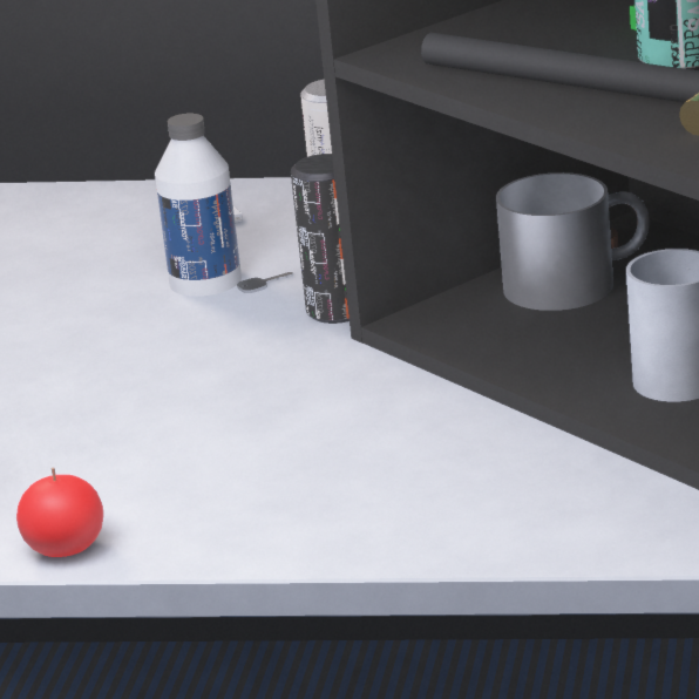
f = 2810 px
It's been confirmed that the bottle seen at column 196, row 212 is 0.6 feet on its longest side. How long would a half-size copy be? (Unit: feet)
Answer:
0.3 feet
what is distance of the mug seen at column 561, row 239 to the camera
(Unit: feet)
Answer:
8.6 feet
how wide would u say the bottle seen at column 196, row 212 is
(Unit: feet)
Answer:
0.2 feet
